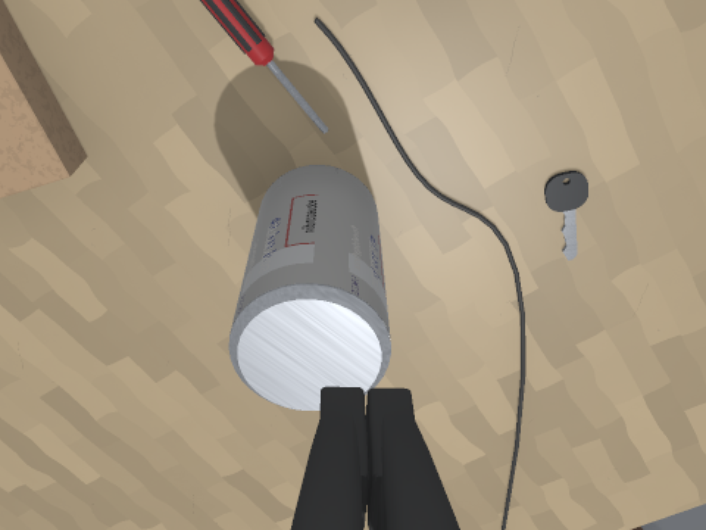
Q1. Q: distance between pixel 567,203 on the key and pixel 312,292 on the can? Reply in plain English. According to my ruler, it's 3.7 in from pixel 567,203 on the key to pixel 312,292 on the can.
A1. You said it's 3.7 in.

